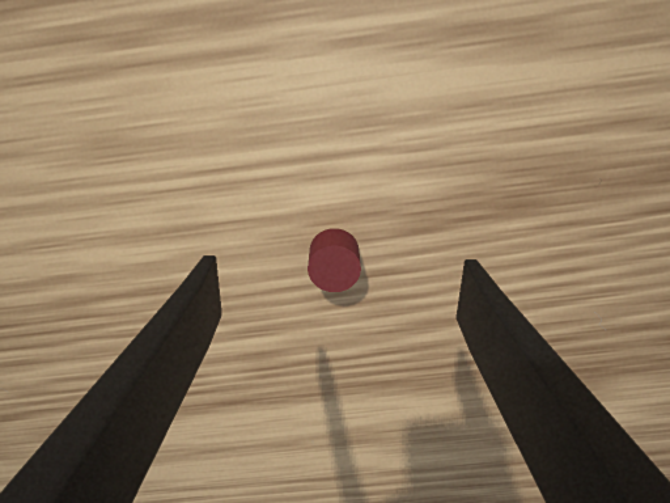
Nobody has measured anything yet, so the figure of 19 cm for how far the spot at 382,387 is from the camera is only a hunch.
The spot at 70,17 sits 22 cm from the camera.
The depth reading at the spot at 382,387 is 32 cm.
